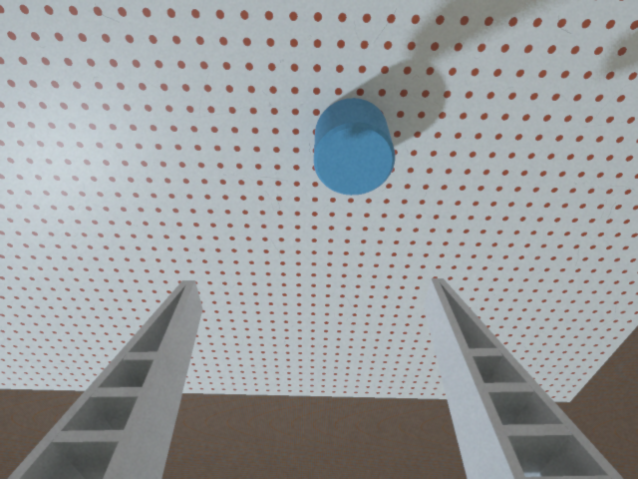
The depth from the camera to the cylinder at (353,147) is 13 cm.
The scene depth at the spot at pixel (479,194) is 17 cm.
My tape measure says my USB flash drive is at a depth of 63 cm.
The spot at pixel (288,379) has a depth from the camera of 28 cm.
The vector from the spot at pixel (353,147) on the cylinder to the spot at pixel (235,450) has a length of 274 cm.
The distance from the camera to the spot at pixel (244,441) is 236 cm.
